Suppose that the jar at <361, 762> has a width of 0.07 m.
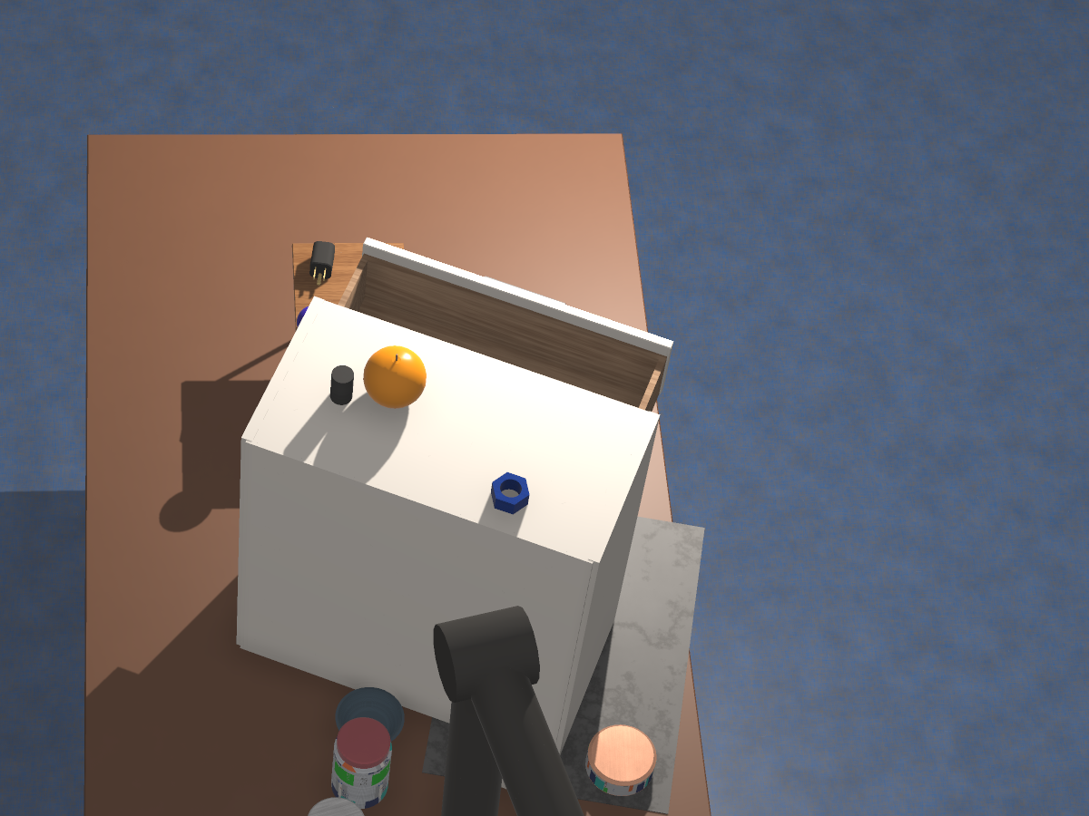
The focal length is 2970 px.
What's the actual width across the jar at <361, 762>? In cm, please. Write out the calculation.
Real size: about 7.0 cm (your figure)
So the width is 7.0 cm.
